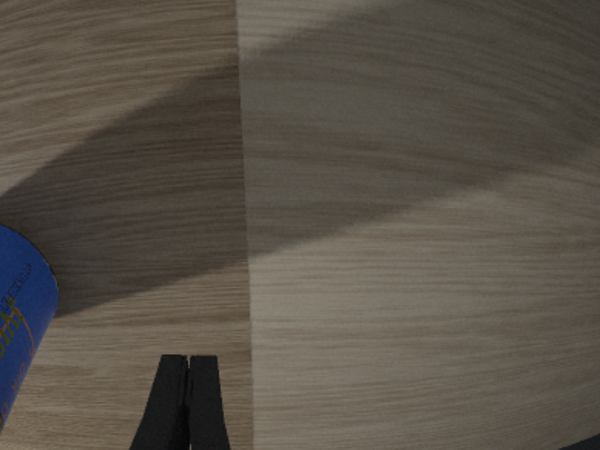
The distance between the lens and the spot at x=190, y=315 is 20.3 cm.
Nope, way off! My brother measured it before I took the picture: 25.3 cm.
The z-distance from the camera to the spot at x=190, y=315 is 25.3 cm.
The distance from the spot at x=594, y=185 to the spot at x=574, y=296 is 11.4 cm.
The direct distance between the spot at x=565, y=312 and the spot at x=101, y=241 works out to 40 cm.
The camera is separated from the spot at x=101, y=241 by 21.7 cm.
